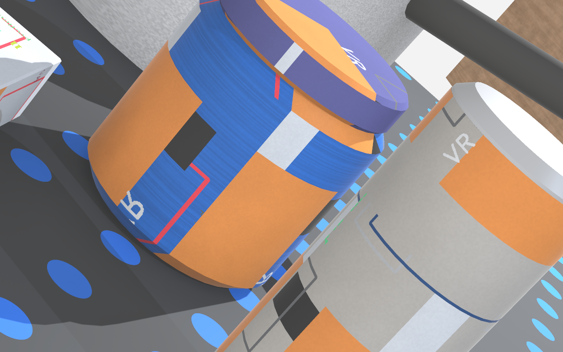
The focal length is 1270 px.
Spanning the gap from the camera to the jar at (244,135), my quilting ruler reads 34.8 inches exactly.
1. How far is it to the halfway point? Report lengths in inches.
17.4 inches
